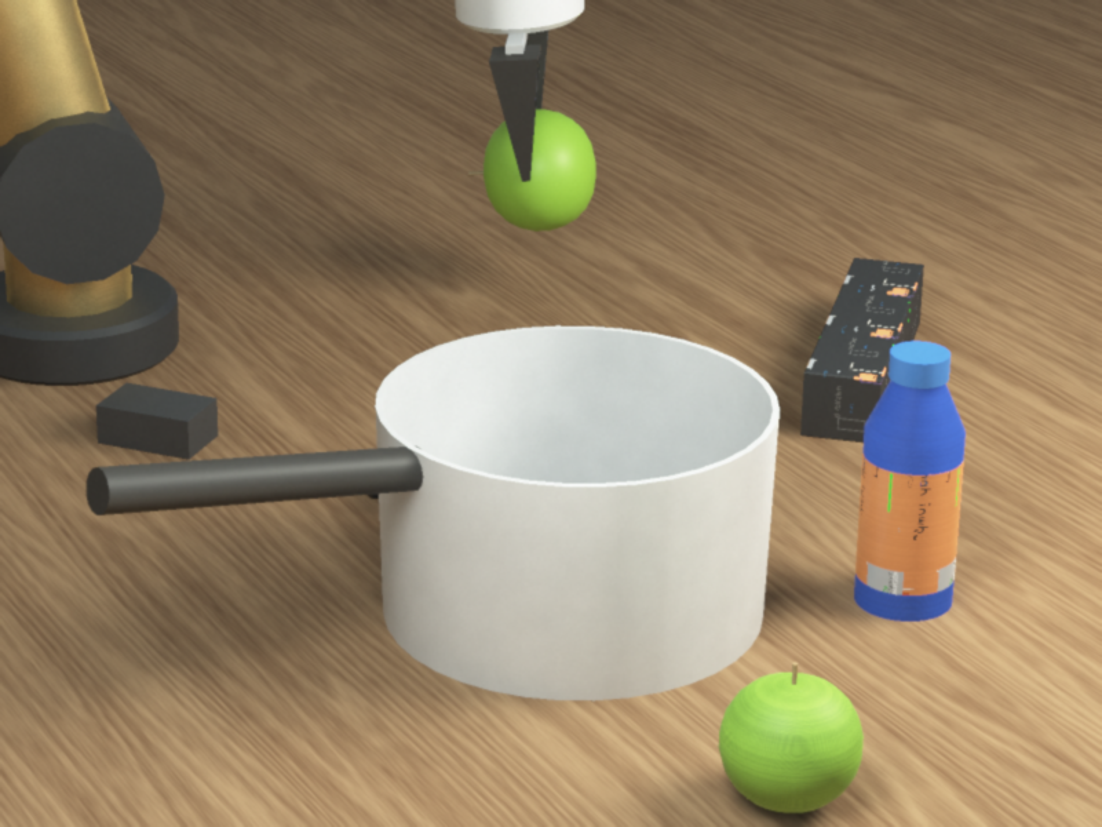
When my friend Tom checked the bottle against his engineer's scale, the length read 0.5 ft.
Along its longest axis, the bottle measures 0.5 ft.
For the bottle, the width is 0.2 ft.
